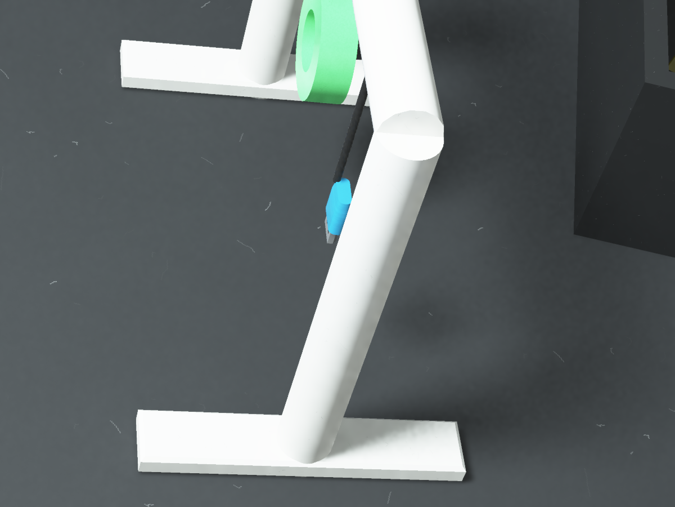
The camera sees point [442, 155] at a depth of 1040 millimeters.
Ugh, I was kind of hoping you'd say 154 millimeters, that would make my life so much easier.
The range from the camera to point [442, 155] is 1040 millimeters.
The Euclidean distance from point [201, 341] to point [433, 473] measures 136 millimeters.
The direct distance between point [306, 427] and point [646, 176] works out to 260 millimeters.
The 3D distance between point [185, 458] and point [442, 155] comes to 277 millimeters.
